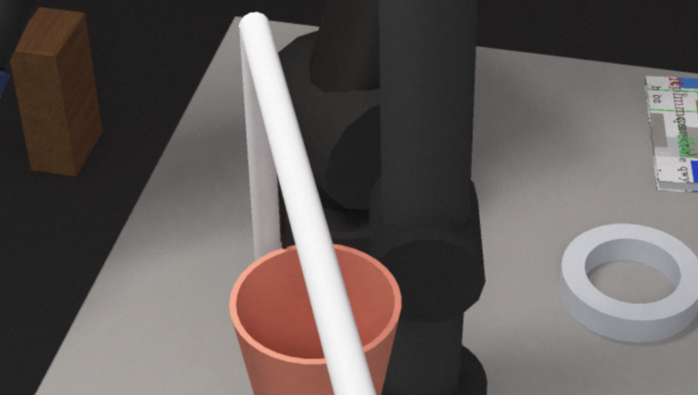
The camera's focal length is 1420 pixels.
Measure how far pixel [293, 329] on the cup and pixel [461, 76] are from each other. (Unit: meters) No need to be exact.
0.21
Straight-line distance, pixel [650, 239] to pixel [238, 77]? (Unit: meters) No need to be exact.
0.44
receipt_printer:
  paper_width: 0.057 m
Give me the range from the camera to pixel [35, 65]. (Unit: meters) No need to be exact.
2.55
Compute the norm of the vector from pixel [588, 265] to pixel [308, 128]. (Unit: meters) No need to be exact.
0.26
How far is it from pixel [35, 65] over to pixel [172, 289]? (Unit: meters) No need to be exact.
1.49
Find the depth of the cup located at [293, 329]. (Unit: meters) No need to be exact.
0.71
